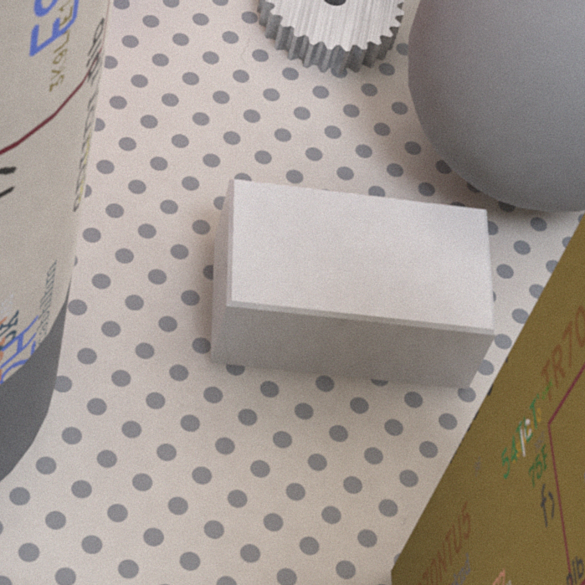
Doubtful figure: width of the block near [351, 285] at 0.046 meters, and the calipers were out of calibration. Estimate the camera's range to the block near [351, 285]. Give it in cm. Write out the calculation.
True size ≈ 3.8 cm
Endpoints: (346, 376), (364, 195)
Size in pixels = √((364 - 346)² + (376 - 195)²) = 182 px
Focal length ≈ 1750 px
Depth = focal length × true size / size in pixels = 1750 × 3.8 / 182 = 36.5 cm
